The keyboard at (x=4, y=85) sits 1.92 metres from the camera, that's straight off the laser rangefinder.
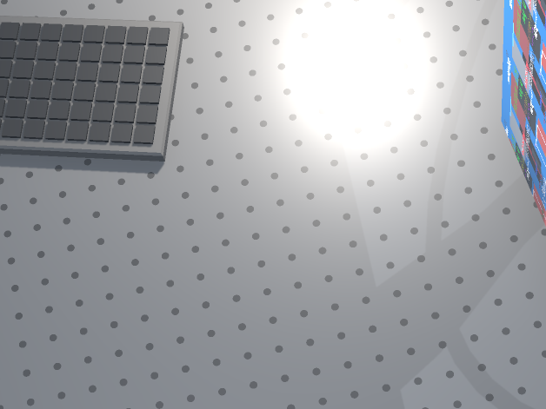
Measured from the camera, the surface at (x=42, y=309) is 1.83 metres away.
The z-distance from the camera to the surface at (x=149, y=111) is 1.89 metres.
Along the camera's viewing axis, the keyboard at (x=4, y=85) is 1.92 metres out.
